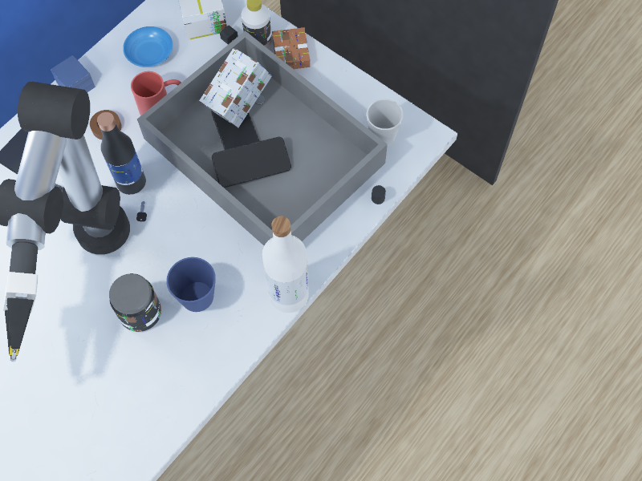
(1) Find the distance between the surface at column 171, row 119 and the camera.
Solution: 1.88m
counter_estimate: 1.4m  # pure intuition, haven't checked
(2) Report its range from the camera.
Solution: 1.88m
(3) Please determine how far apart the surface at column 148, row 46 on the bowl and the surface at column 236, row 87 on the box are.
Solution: 0.3m
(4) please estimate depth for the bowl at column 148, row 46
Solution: 1.96m
